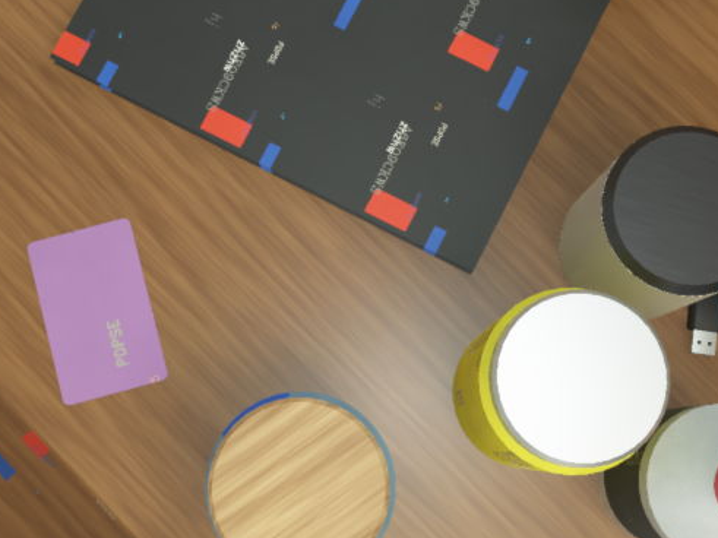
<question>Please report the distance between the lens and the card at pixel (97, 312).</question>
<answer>0.594 m</answer>
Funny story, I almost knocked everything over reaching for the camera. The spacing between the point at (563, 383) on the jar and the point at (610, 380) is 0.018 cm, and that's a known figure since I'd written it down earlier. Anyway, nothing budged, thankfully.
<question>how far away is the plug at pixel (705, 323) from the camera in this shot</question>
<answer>0.589 m</answer>
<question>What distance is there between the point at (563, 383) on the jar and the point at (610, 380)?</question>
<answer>Roughly 0.018 m. The 0.018 cm figure must have the wrong number or unit.</answer>
